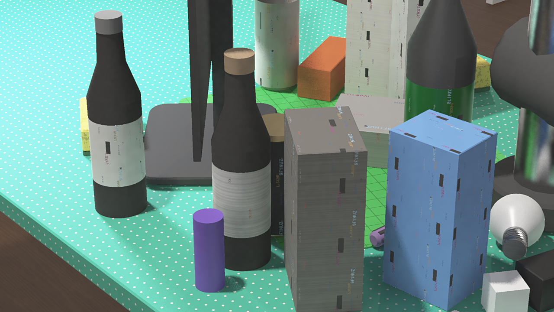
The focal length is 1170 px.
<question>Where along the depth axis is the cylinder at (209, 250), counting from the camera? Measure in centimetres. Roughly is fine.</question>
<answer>115 cm.</answer>
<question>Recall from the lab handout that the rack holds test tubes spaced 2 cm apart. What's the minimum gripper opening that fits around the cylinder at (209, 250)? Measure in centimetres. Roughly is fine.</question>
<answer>3 cm.</answer>
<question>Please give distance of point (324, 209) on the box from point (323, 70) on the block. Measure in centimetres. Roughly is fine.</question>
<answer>52 cm.</answer>
